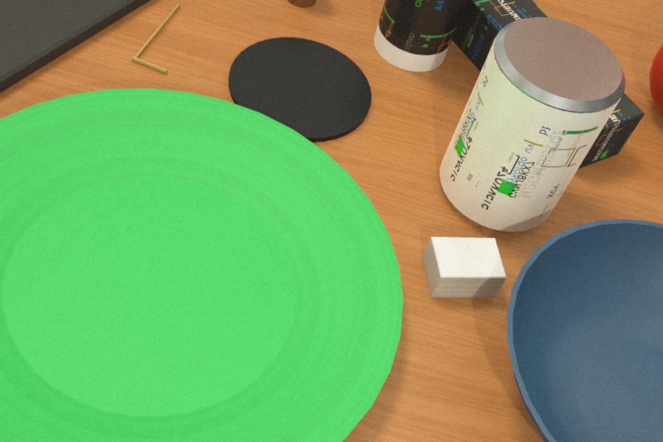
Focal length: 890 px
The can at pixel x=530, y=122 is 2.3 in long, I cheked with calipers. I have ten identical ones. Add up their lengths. 23 in
